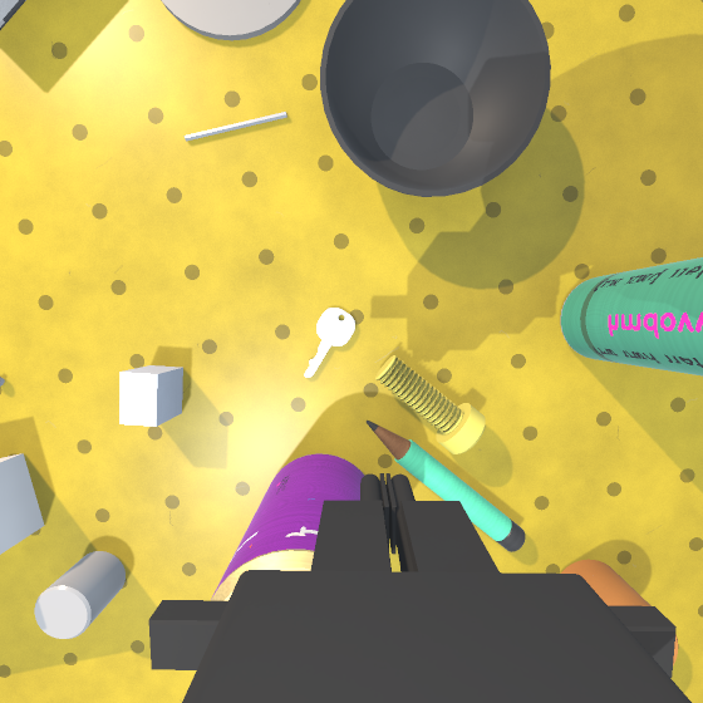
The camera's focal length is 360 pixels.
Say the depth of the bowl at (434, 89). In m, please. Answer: 0.22 metres.
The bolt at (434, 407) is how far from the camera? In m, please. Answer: 0.217 metres.
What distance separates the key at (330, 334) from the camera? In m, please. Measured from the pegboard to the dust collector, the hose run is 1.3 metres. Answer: 0.233 metres.
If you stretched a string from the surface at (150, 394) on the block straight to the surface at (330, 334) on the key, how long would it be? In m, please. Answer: 0.112 metres.
